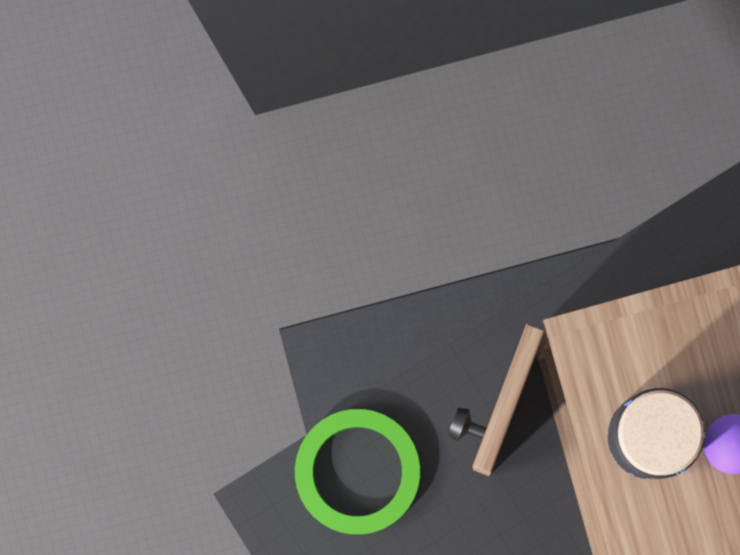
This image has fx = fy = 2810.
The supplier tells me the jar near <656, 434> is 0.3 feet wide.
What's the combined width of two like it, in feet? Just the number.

0.6

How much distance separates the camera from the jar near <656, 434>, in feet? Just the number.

8.4

